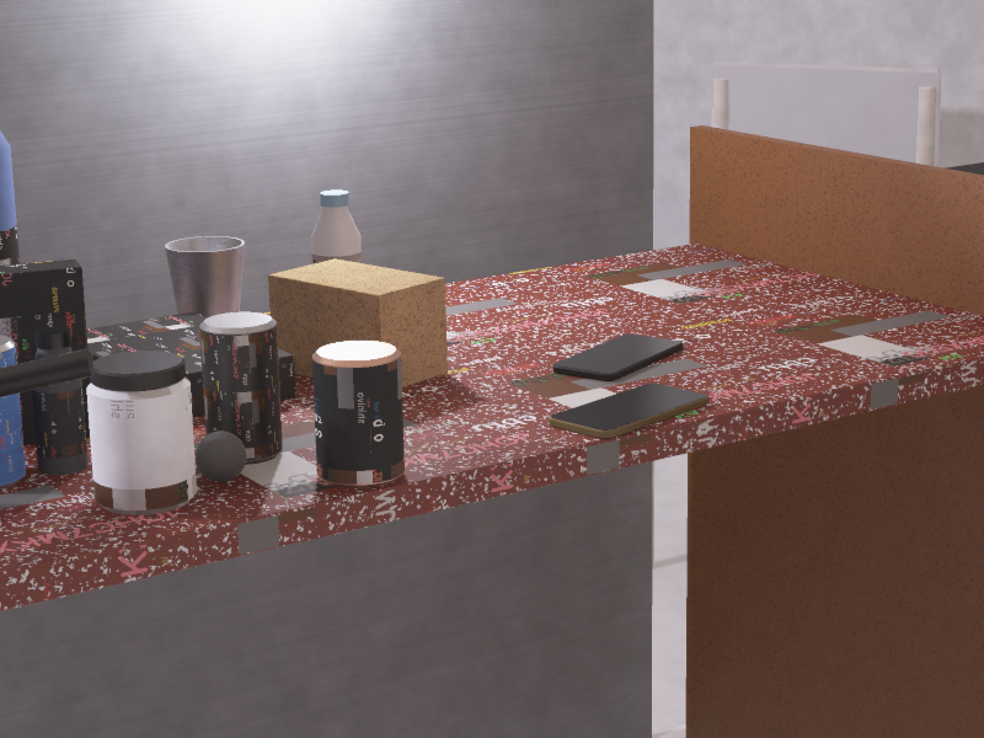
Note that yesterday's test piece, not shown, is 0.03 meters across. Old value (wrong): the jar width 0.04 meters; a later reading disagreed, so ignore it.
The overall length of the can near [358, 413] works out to 0.12 meters.
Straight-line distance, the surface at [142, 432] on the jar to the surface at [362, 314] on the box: 0.39 meters.
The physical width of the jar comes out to 0.08 meters.
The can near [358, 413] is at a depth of 1.66 meters.
